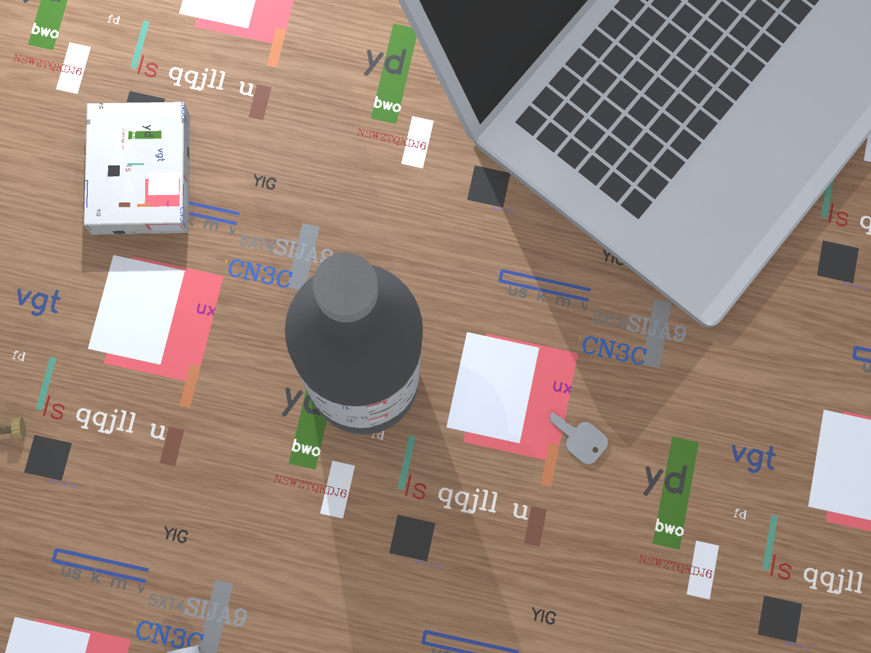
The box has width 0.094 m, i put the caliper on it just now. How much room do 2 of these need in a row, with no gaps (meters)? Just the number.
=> 0.188
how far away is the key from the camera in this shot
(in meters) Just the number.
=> 1.201
